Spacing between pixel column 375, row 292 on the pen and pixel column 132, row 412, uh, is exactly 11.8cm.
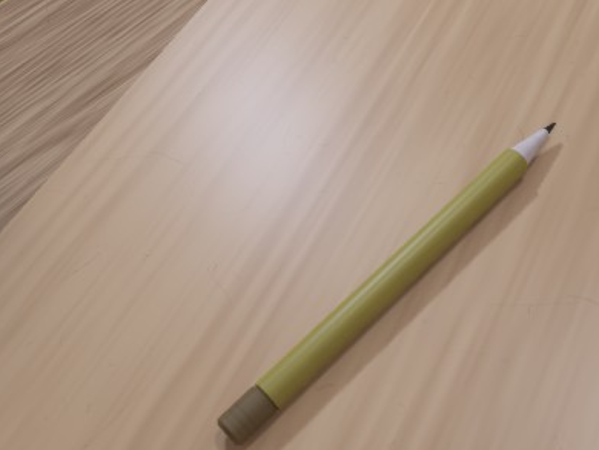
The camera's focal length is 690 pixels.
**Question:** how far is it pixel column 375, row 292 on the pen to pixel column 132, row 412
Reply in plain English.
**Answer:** 11.8cm, going by the figure you gave.

